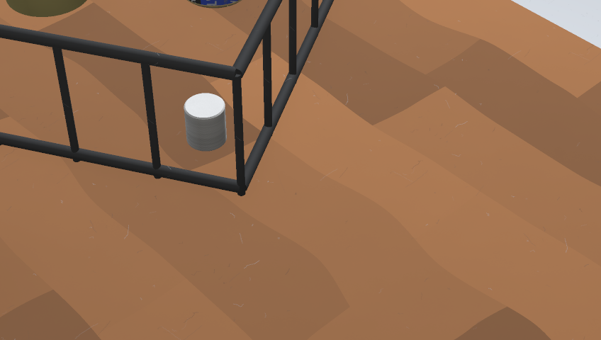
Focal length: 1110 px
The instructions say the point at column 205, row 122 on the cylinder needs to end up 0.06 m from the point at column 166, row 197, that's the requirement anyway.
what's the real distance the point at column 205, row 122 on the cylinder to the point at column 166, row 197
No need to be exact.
~0.05 m
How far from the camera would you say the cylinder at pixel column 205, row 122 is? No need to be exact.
~0.63 m
